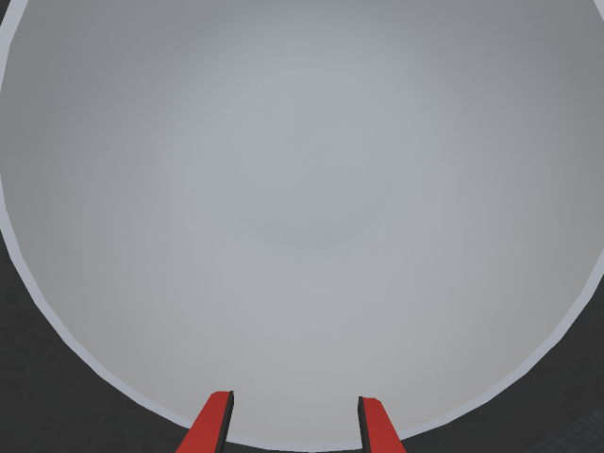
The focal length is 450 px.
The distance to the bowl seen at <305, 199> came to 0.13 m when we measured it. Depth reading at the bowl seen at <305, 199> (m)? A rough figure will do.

0.13 m

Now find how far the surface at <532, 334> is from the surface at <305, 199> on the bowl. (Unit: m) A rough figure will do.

0.07 m

